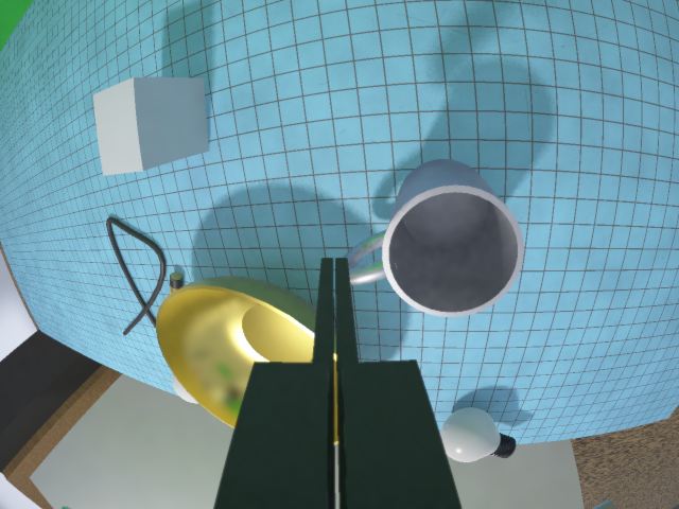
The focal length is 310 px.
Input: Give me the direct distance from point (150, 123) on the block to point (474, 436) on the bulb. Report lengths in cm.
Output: 35.7
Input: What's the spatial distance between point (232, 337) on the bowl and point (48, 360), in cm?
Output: 186.9
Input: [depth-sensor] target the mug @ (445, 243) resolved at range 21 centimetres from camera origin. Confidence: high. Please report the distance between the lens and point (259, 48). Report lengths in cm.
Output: 18.4
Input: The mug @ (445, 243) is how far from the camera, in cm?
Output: 21
